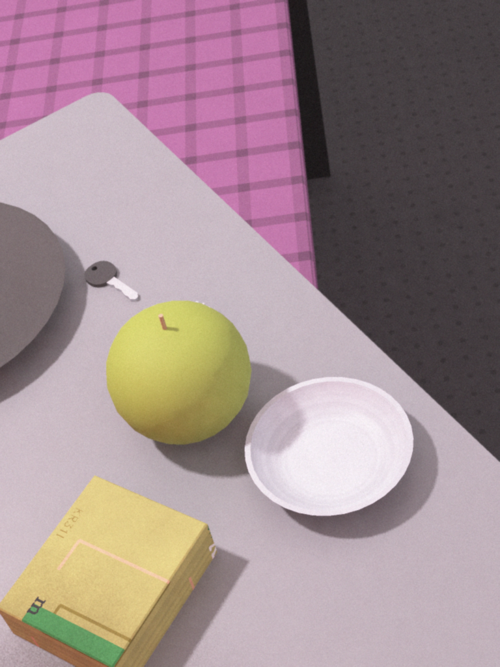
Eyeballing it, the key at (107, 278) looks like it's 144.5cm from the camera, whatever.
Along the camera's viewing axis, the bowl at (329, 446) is 62.9cm out.
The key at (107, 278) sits 74.4cm from the camera.
